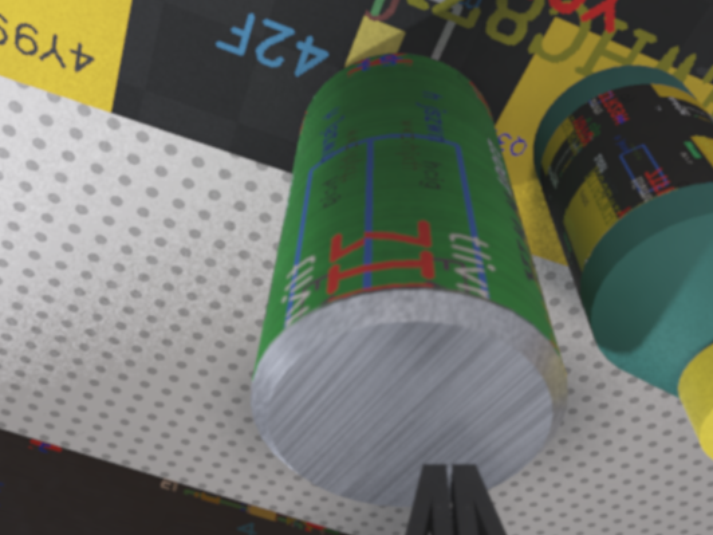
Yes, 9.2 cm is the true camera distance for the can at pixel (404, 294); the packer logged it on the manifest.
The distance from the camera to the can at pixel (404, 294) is 9.2 cm.
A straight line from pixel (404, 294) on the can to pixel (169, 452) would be 19.3 cm long.
